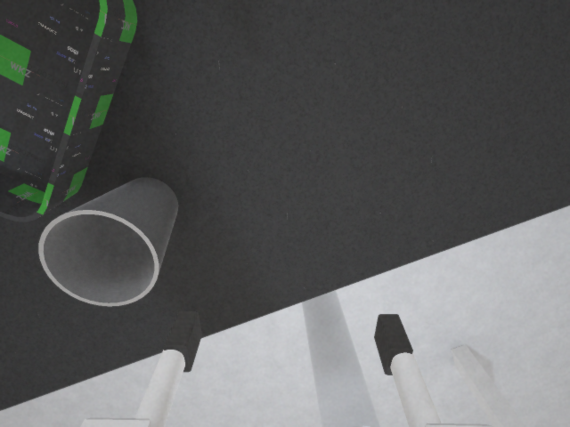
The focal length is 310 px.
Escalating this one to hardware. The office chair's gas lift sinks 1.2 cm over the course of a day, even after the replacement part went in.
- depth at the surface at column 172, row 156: 29.4 cm.
